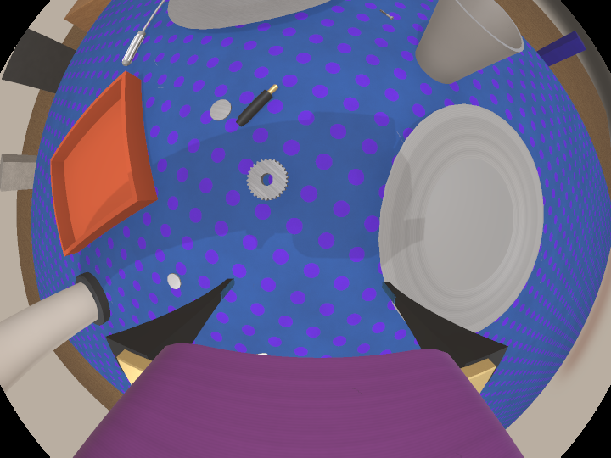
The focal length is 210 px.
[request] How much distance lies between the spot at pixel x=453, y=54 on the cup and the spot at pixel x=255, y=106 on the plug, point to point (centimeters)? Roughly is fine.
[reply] I get 19 centimetres.
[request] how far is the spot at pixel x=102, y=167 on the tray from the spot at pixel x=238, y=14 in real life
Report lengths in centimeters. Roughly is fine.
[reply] Close to 26 centimetres.
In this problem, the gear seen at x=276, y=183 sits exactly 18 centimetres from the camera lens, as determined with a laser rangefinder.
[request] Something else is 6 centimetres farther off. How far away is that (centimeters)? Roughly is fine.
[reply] Going by the figure you gave, it's 24 centimetres.
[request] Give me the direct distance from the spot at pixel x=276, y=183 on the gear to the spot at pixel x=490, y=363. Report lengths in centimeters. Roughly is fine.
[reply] 18 centimetres
